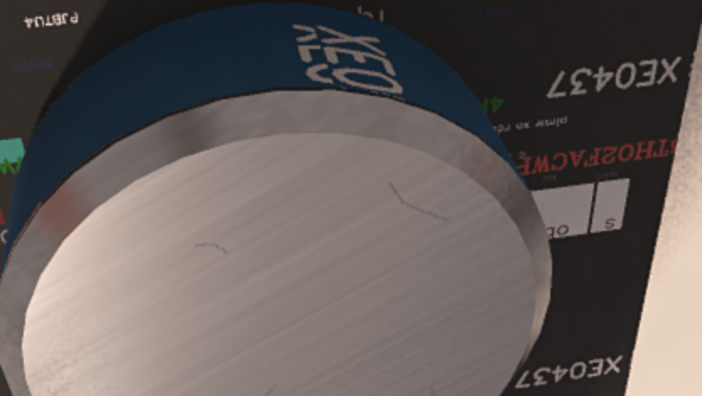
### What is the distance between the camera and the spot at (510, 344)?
15.7 cm

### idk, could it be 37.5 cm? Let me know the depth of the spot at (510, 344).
15.7 cm

